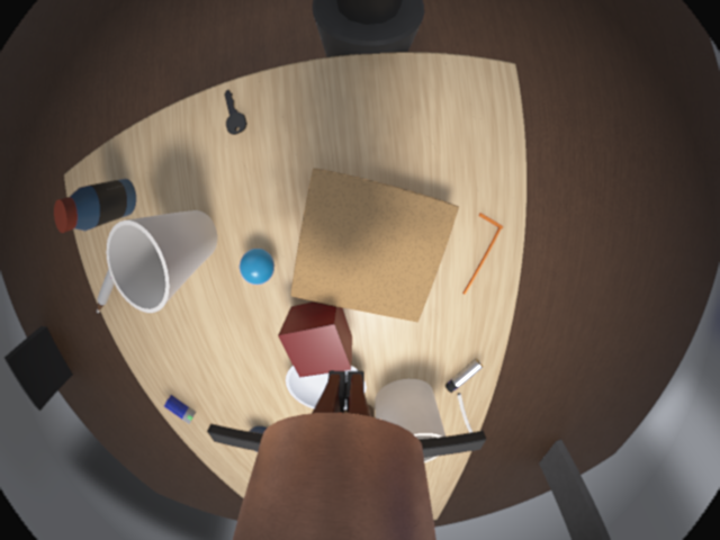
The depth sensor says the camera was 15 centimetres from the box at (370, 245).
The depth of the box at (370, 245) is 15 centimetres.
